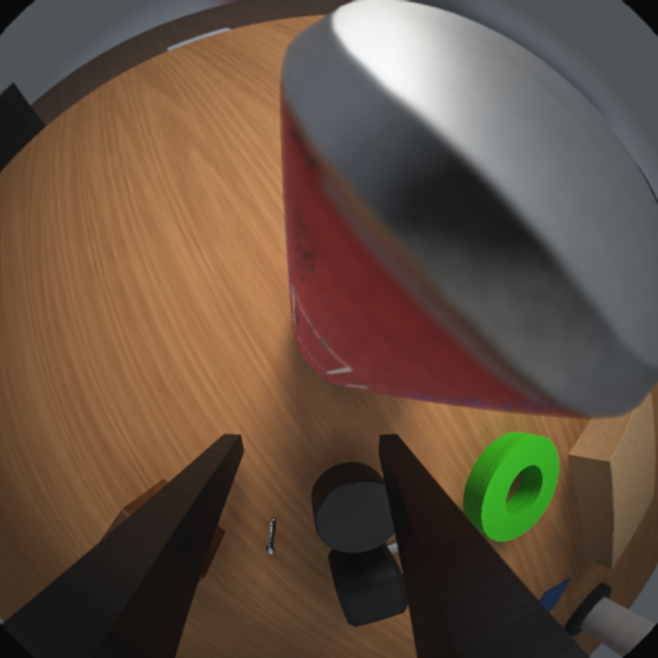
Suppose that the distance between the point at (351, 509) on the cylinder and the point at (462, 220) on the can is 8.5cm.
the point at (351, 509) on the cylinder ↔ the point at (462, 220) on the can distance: 8.5cm
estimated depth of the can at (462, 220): 0.8cm
